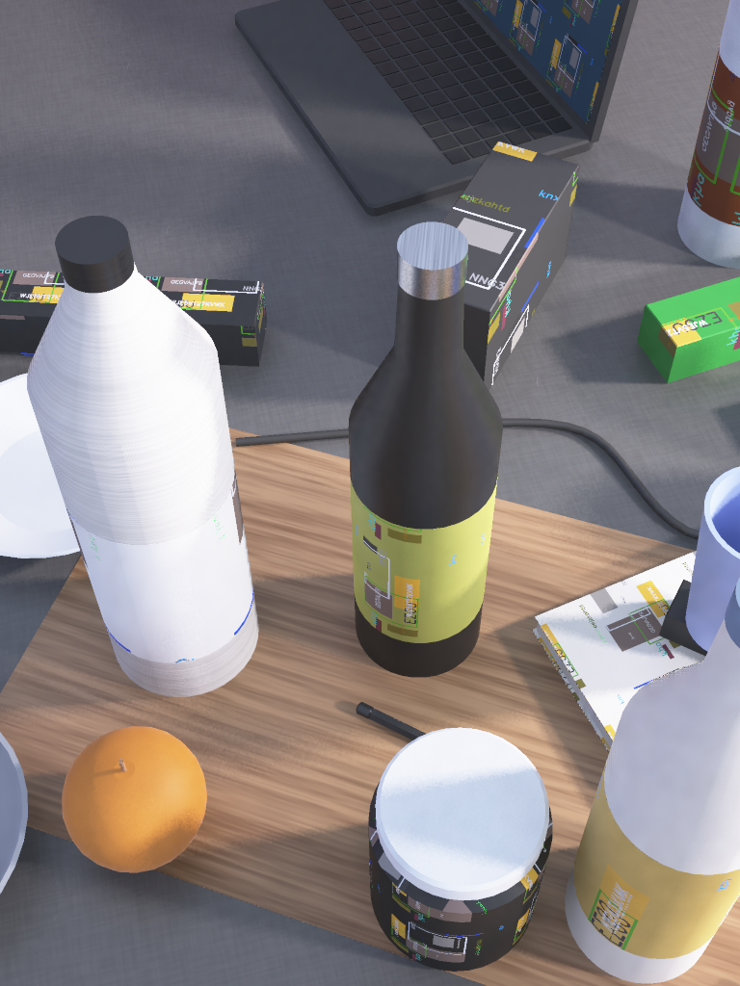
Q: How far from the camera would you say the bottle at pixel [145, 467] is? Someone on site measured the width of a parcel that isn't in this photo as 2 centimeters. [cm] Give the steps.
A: Real span ~ 8.5 cm
Opposite edges: (57, 483), (227, 427)
Apparent span = sqrt((227 - 57)**2 + (483 - 427)**2) = 179 px
Focal length ~ 1260 px
Depth = focal length * real span / apparent span = 1260 * 8.5 / 179 = 59.8 cm
